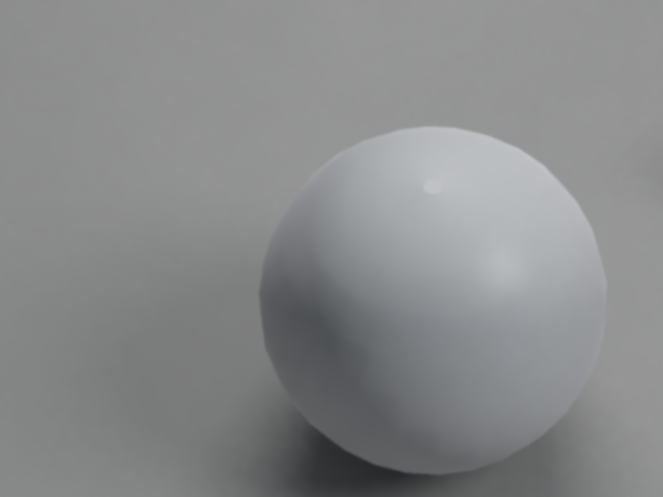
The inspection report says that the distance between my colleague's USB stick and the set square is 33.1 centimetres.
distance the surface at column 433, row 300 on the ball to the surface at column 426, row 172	2.3 centimetres
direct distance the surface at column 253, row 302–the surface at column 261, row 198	2.7 centimetres
